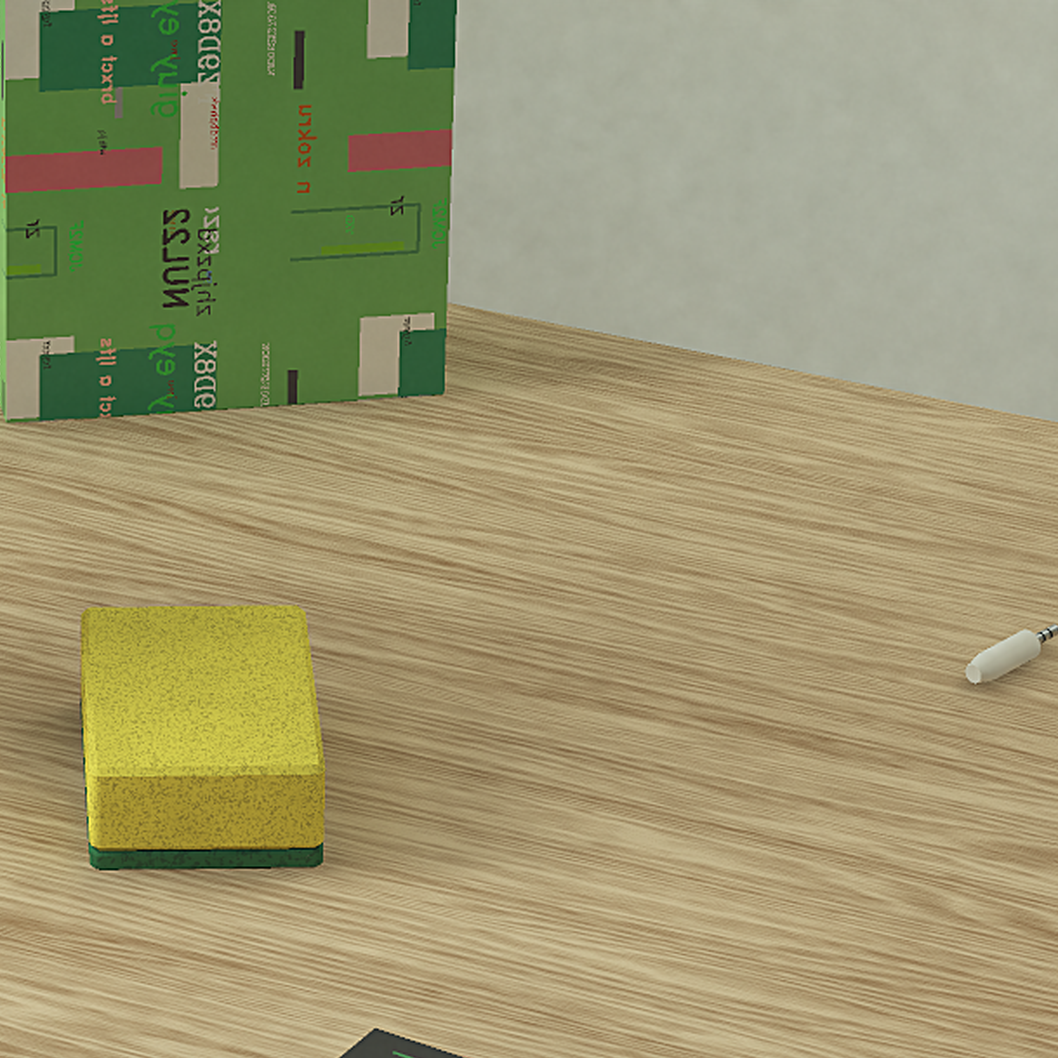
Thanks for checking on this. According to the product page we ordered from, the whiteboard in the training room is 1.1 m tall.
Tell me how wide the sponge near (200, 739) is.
Roughly 0.07 m.
